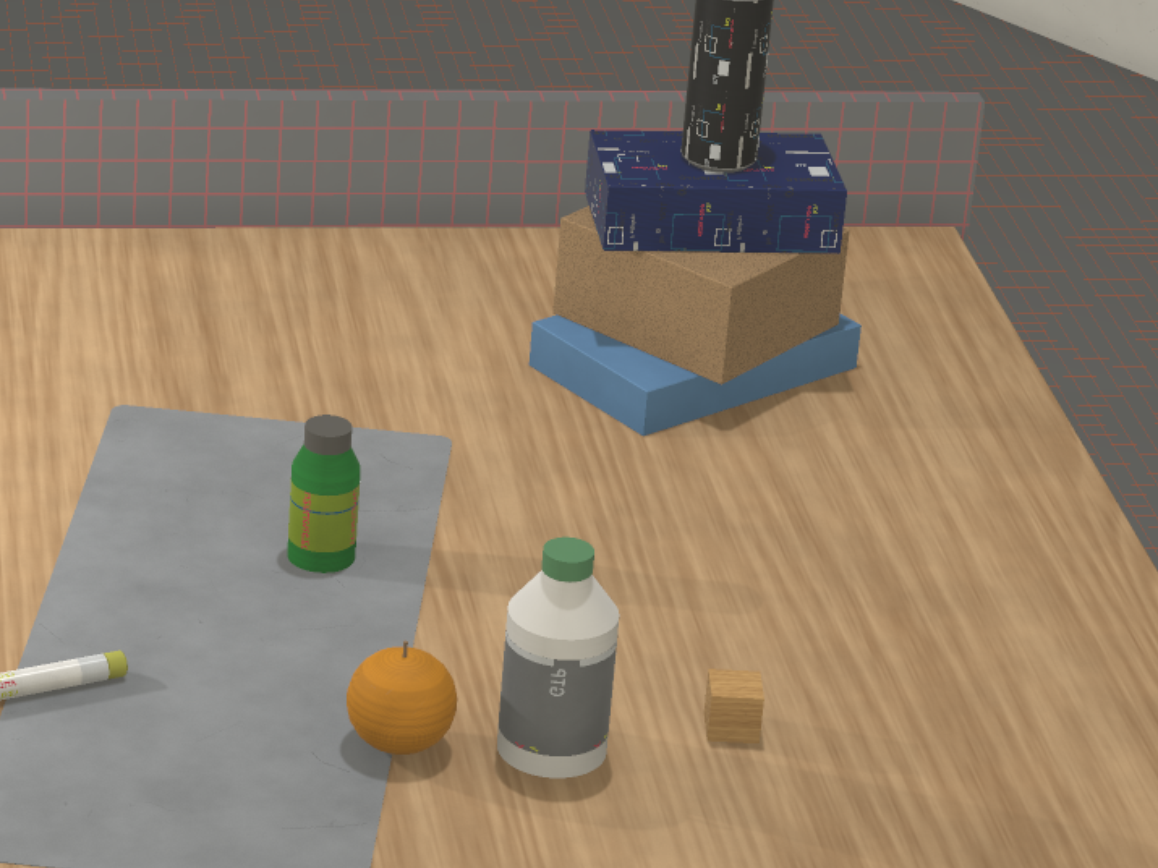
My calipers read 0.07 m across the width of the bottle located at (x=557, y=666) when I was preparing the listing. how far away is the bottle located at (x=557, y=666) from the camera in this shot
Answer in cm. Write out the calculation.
True size ≈ 7.0 cm (given)
Edge pixels: (504, 652), (615, 662)
Apparent size = √((615 - 504)² + (662 - 652)²) = 111 px
Focal length ≈ 4030 px
Depth = focal length × true size / apparent size = 4030 × 7.0 / 111 = 254.1 cm
